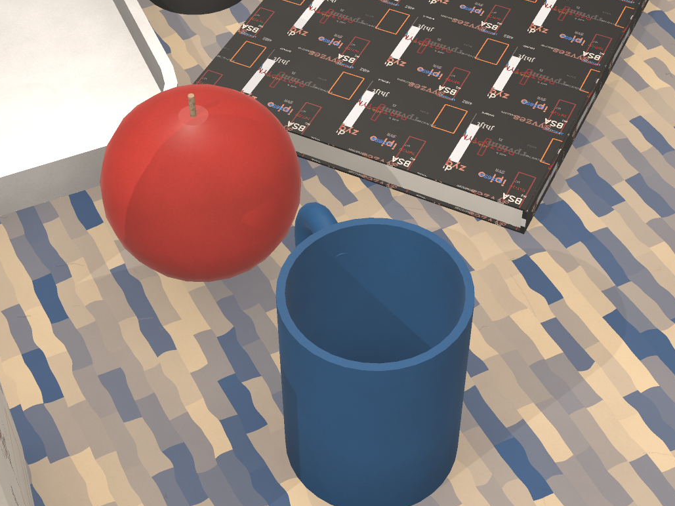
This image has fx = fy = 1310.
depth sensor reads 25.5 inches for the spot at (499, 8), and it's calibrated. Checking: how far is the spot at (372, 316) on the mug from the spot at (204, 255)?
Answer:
Roughly 2.8 inches
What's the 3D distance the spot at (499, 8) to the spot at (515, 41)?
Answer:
Roughly 1 inch
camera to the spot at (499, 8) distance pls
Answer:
25.5 inches
